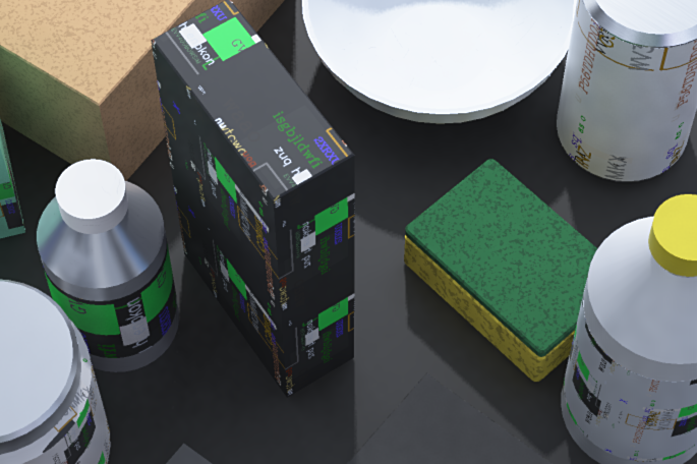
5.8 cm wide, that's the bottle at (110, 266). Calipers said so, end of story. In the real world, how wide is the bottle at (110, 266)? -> 5.8 cm
